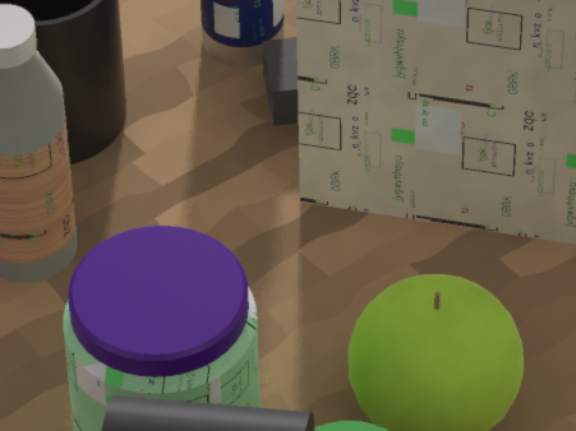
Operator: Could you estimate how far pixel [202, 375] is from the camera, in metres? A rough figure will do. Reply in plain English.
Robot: Pixel [202, 375] has a depth from the camera of 1.4m.
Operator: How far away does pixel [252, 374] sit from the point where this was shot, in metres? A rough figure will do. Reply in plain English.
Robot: The camera is separated from pixel [252, 374] by 1.4m.
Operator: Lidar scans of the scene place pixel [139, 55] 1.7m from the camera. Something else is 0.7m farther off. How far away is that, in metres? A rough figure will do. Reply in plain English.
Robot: Going by the figure you gave, it's 2.4m.
